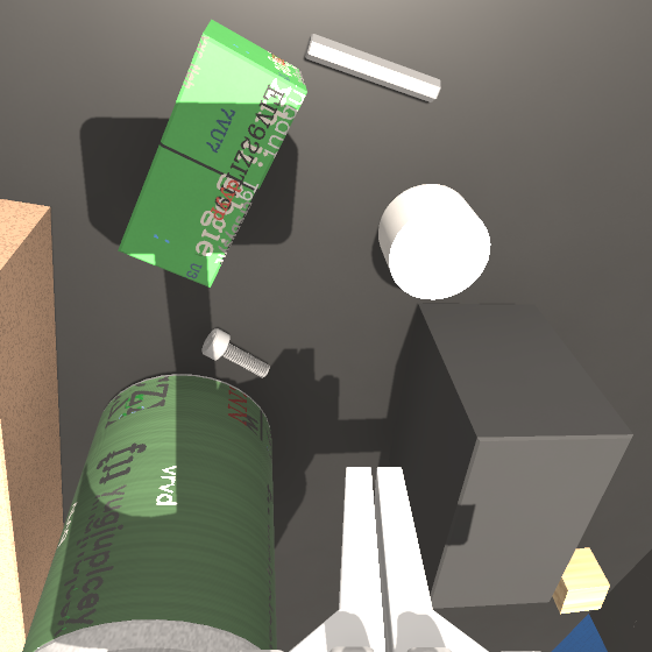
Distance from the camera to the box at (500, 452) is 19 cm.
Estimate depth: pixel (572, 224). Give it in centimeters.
That's 24.2 cm.
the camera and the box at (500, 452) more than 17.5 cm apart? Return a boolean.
True
